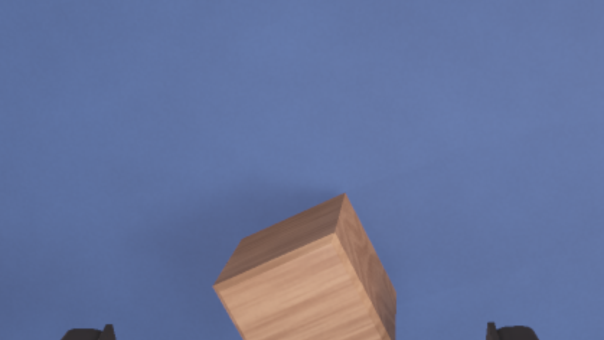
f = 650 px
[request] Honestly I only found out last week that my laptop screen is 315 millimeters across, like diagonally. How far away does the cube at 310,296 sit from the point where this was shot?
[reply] Around 119 millimeters.
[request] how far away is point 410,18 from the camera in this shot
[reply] I'd say 127 millimeters.
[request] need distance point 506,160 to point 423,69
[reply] Roughly 26 millimeters.
